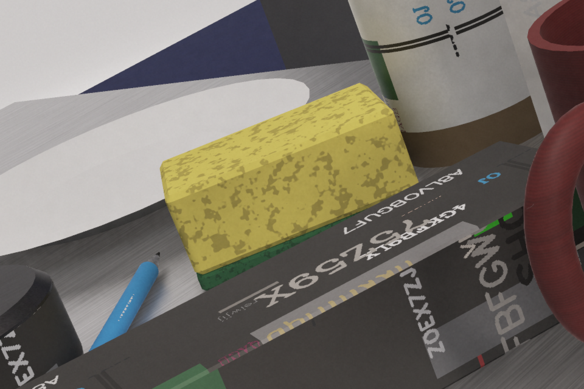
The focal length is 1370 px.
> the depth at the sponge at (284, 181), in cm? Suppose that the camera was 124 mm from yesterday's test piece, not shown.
Around 48 centimetres.
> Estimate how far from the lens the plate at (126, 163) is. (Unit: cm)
Around 69.6 centimetres.
